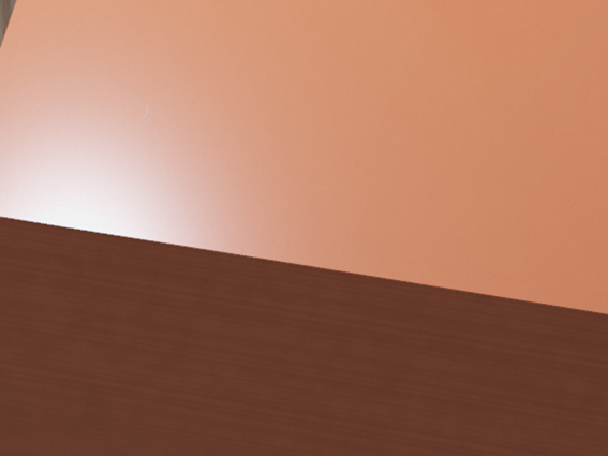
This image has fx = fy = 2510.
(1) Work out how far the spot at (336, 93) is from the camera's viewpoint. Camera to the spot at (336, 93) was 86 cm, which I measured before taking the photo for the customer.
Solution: The depth of the spot at (336, 93) is 86 cm.
